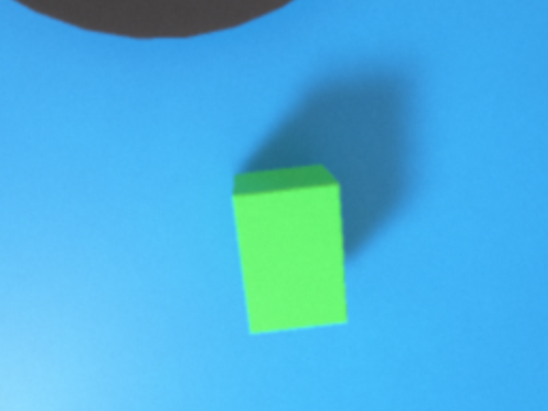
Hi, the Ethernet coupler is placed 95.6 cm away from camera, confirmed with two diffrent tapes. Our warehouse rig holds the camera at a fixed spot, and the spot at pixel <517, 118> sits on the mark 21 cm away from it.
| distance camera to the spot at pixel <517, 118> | 21 cm. |
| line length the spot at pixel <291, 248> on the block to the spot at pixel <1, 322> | 12.5 cm. |
